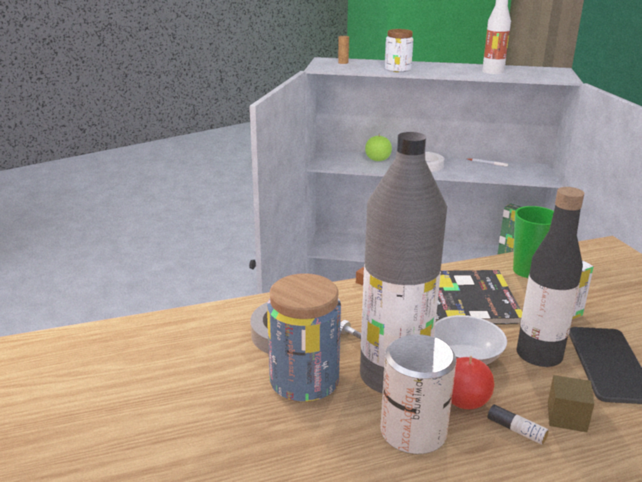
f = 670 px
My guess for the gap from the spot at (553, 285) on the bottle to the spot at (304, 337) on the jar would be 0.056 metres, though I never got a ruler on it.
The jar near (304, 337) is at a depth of 0.747 metres.
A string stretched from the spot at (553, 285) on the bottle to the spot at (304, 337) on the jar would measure 0.309 metres.
